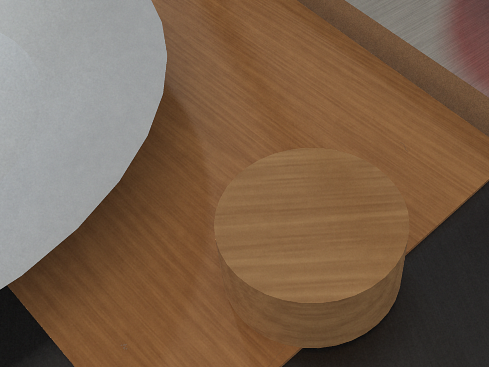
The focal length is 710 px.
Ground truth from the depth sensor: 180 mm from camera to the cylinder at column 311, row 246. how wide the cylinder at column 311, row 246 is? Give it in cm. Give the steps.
Distance from the camera ≈ 18.0 cm (your figure)
Endpoints: (215, 235), (404, 260)
Size in the image = √((404 − 215)² + (260 − 235)²) = 191 px
Actual size = distance from the camera × size in the image ÷ focal length = 18.0 × 191 ÷ 710 = 4.8 cm
